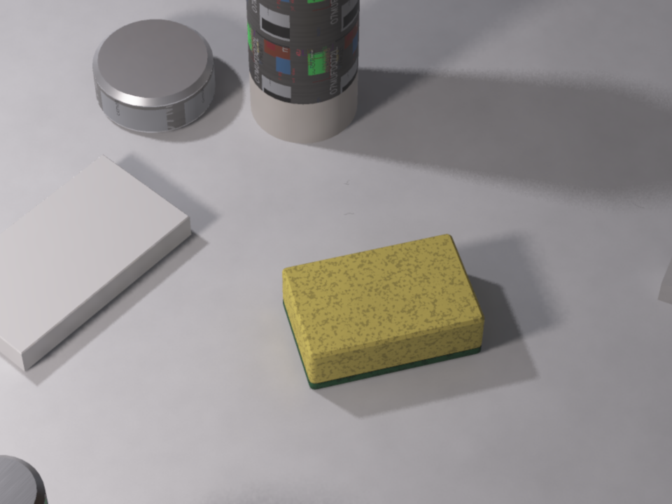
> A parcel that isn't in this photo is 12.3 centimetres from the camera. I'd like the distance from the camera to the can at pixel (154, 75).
Somewhere near 132.6 centimetres.
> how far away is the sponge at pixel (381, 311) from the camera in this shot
About 119.8 centimetres.
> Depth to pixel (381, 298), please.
I'd estimate 120.4 centimetres.
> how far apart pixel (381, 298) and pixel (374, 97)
About 21.1 centimetres, straight-line.
